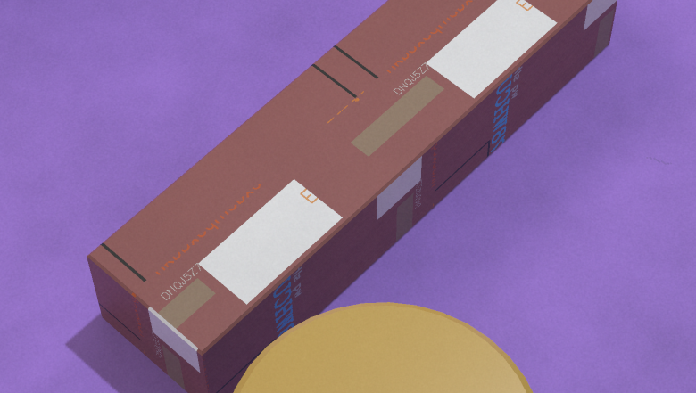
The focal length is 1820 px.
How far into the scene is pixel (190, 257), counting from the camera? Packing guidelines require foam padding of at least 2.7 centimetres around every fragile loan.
52.8 centimetres

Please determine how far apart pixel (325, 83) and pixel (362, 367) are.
15.6 centimetres

